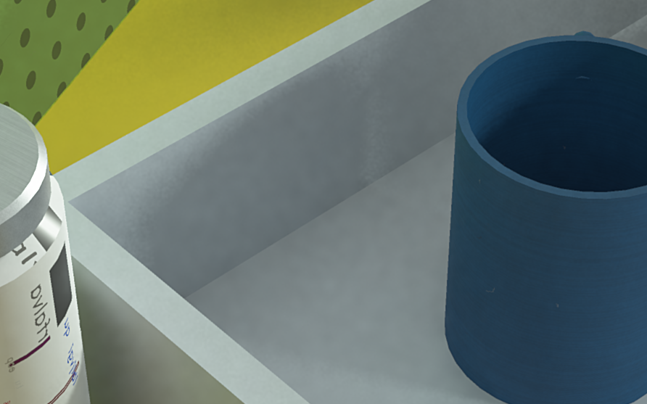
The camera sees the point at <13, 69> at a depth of 38.1 in.
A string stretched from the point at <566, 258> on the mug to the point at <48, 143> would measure 9.6 in.
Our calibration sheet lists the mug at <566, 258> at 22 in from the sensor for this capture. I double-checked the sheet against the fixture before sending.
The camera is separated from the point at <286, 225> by 26.3 in.
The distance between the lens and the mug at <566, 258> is 22 in.
